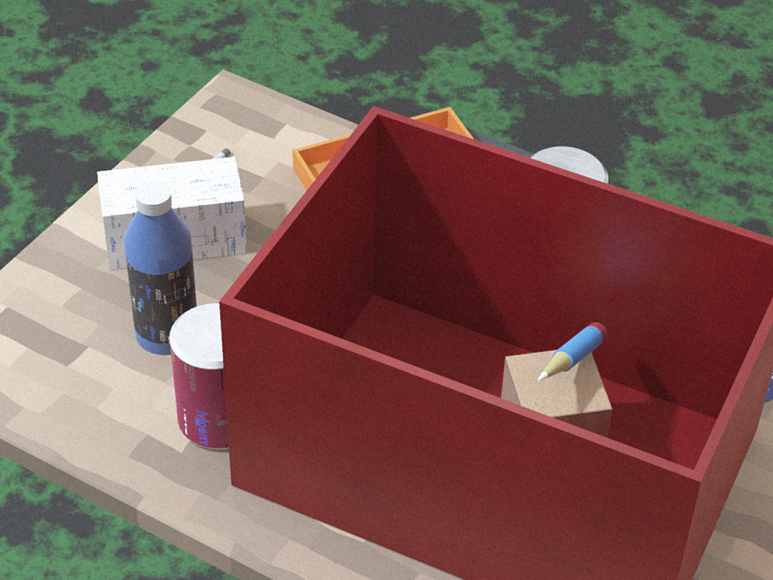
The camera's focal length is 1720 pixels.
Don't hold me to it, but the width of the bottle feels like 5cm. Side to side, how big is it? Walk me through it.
Depth ≈ 147.8 cm
Edges: (128, 271), (193, 264)
Size in the image = √((193 − 128)² + (271 − 264)²) = 65 px
True size = depth × size in the image / focal length = 147.8 × 65 / 1720 = 5.6 cm
